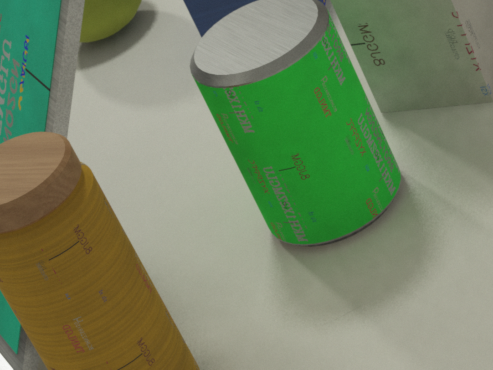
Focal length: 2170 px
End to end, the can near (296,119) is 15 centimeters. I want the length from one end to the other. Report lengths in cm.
15

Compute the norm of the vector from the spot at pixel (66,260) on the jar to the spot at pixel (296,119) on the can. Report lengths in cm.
18

